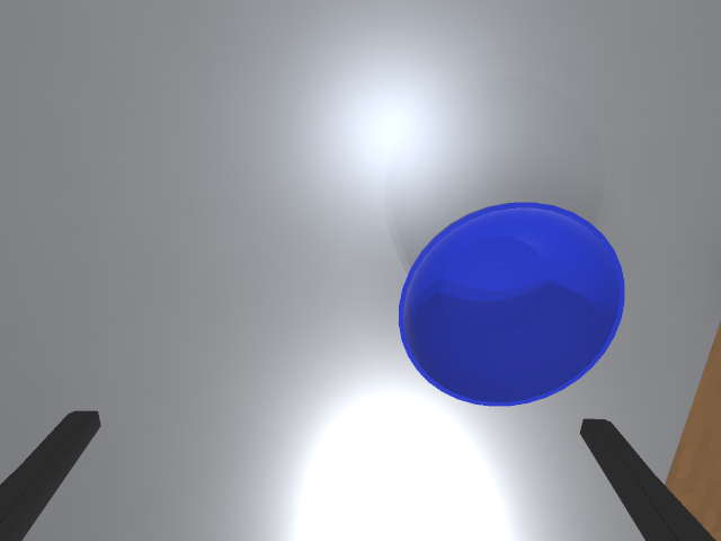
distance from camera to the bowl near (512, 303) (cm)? ~31.8 cm
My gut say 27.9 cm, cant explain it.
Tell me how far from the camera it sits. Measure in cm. ~31.8 cm
